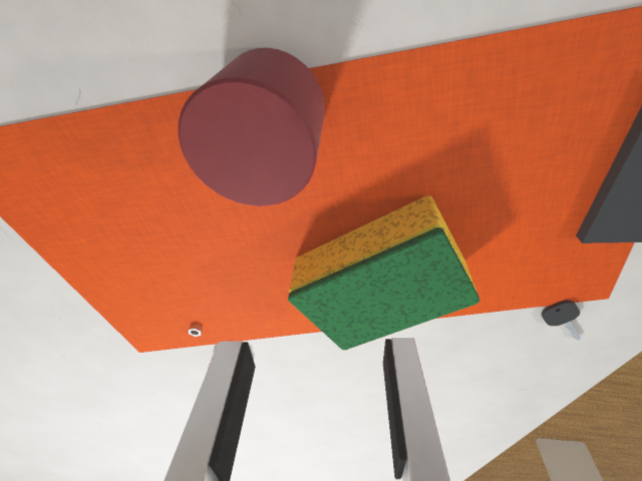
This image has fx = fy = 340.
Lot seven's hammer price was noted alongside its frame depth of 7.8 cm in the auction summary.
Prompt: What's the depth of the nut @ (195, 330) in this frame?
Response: About 29.5 cm

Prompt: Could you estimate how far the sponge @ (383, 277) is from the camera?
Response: About 19.4 cm

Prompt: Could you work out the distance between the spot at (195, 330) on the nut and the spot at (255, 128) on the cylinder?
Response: About 21.8 cm

